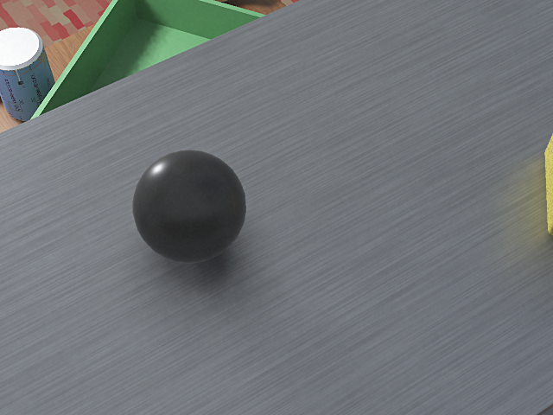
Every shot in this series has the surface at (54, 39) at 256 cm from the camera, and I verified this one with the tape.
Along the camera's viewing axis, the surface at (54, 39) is 256 cm out.
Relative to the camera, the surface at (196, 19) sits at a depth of 150 cm.
